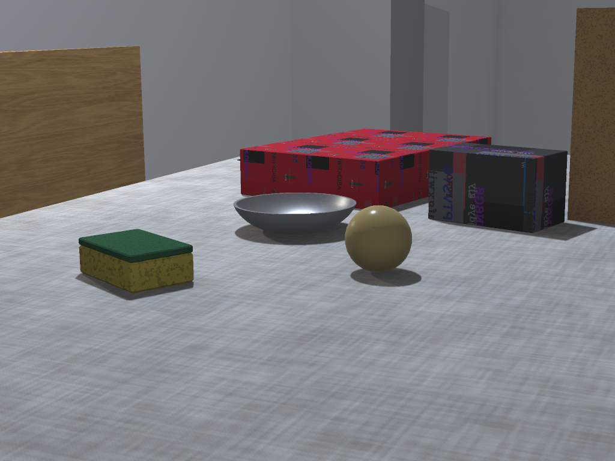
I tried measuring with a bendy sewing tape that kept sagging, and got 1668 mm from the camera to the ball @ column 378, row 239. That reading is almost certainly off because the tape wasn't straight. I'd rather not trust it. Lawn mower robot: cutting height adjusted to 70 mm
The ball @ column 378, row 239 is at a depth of 826 mm.
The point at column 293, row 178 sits 1196 mm from the camera.
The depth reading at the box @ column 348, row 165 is 1146 mm.
